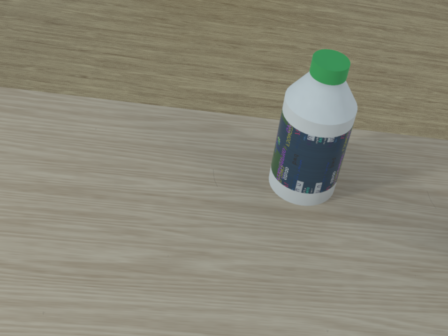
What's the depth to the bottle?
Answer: about 533 mm
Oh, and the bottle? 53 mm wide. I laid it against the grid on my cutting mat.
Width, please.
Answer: 53 mm
